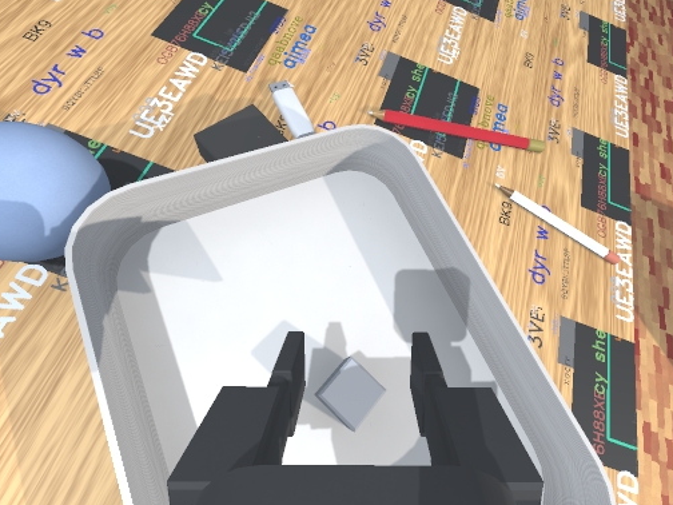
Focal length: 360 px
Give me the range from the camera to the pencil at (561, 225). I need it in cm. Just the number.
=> 25.6
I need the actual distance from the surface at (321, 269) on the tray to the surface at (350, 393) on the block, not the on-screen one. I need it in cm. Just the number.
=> 7.5
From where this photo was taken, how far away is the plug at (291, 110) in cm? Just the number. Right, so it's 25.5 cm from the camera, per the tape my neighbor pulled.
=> 25.5
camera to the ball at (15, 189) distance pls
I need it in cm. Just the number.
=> 15.9
